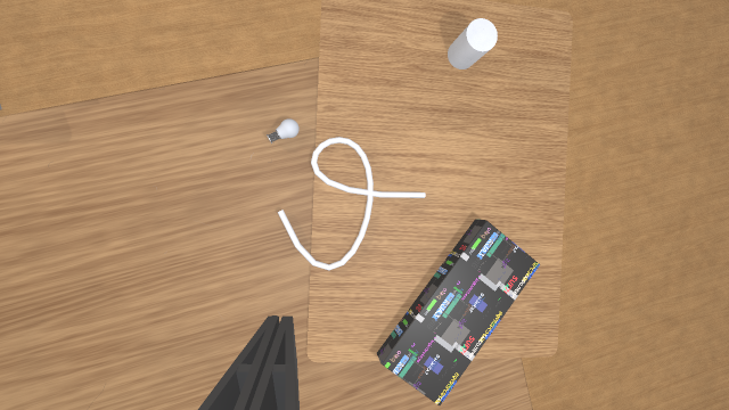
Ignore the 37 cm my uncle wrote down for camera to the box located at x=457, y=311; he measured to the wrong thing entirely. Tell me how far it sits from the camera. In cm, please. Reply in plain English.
39.9 centimetres from the camera.
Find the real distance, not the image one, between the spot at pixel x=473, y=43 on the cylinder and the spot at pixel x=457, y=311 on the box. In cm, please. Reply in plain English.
The distance is about 28.9 centimetres.
